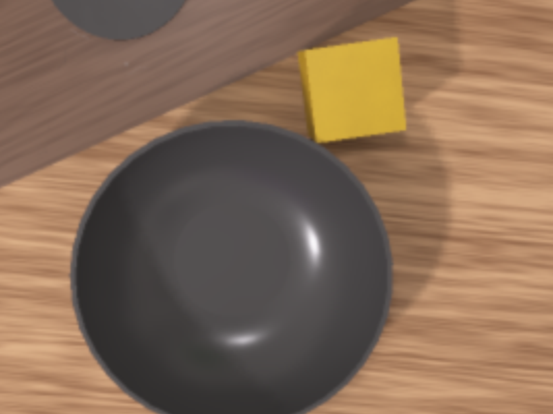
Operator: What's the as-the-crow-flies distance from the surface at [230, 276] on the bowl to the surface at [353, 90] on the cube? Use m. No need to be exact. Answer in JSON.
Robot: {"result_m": 0.14}
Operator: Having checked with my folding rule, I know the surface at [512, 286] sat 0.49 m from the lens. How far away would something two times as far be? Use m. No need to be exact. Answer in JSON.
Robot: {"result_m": 0.98}
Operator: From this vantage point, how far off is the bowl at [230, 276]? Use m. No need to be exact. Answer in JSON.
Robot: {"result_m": 0.47}
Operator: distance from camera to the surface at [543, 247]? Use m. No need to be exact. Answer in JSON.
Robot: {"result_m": 0.49}
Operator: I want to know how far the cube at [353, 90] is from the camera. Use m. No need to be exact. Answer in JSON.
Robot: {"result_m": 0.41}
